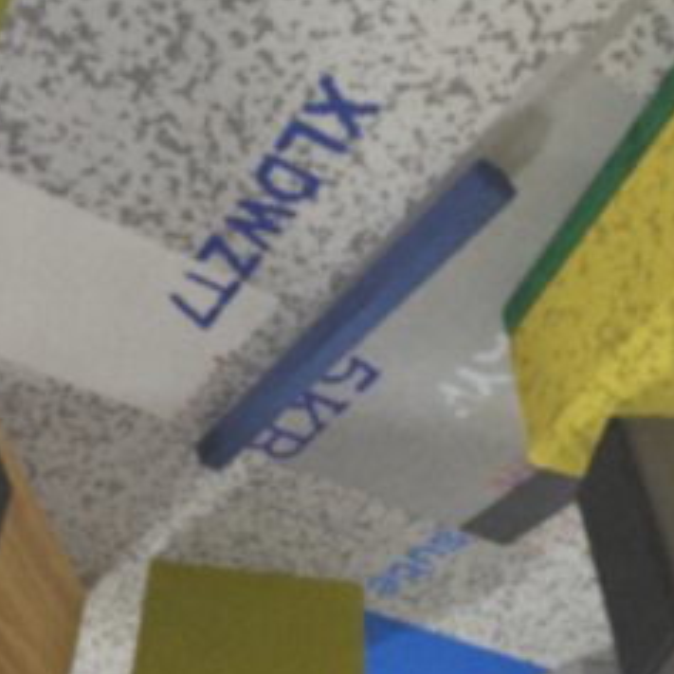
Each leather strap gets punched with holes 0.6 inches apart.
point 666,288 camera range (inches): 4
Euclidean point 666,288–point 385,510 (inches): 3.9
